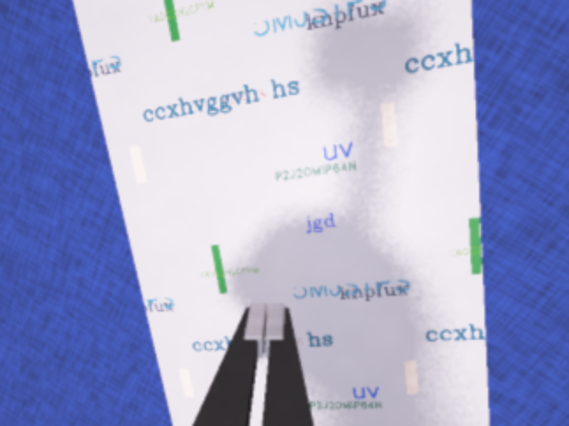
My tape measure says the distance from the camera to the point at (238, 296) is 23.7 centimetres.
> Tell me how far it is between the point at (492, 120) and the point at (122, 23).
22.4 centimetres
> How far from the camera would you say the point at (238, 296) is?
23.7 centimetres
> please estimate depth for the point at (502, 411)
21.3 centimetres
